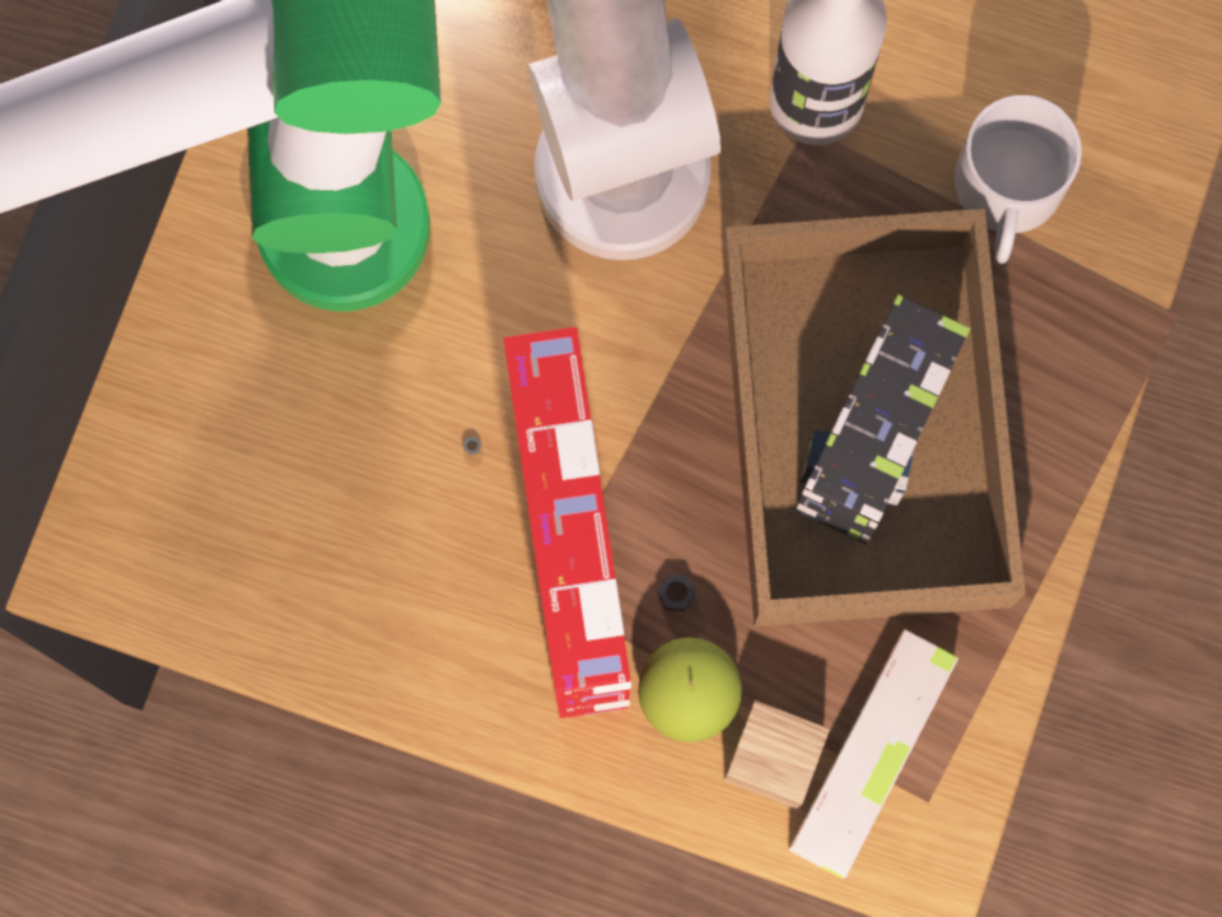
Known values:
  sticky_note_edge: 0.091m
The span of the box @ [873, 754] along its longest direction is 0.19m.
